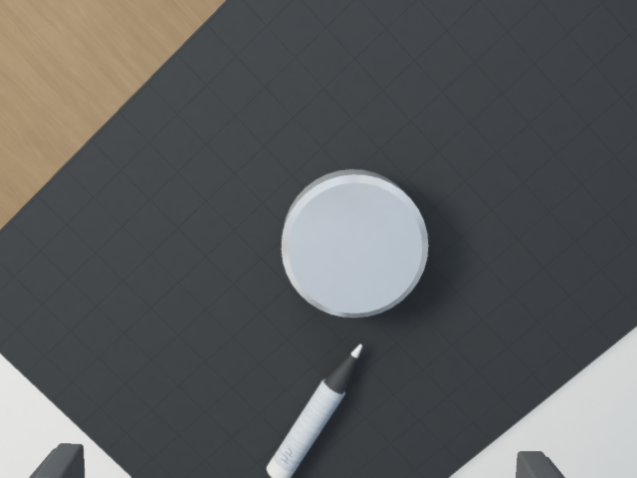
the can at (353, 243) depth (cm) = 42
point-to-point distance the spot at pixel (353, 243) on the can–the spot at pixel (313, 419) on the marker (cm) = 12.2
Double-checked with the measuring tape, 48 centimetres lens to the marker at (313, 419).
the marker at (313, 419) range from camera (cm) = 48
